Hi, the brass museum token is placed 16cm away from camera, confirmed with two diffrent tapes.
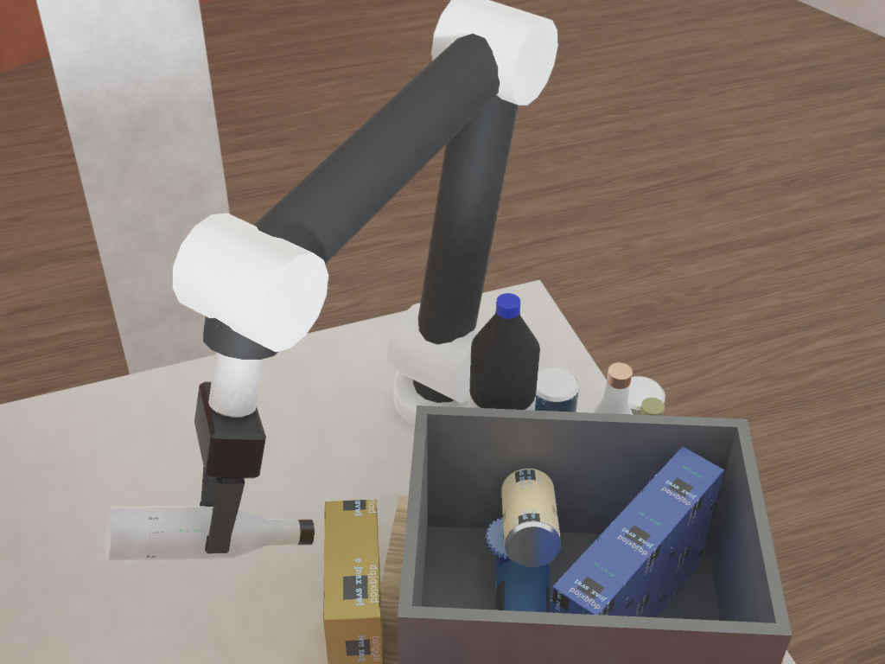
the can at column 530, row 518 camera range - 131cm
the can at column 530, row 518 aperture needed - 6cm
